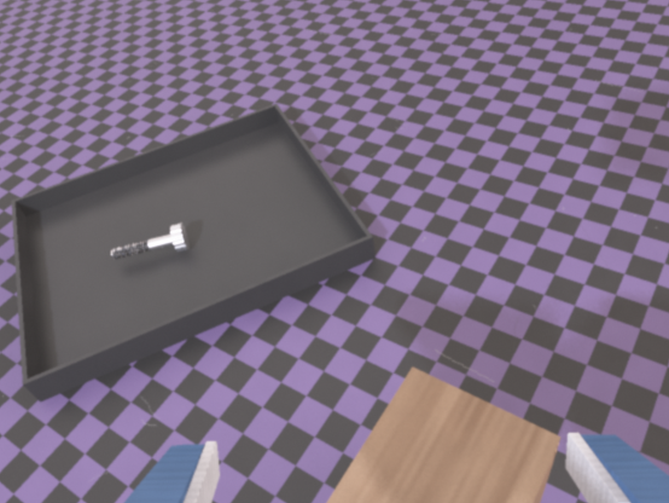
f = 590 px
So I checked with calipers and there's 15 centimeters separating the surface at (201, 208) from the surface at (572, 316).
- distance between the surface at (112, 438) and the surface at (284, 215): 10 centimeters.
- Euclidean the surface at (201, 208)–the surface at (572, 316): 15 centimeters.
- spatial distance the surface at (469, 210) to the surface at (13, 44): 34 centimeters.
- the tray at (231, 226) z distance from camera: 24 centimeters.
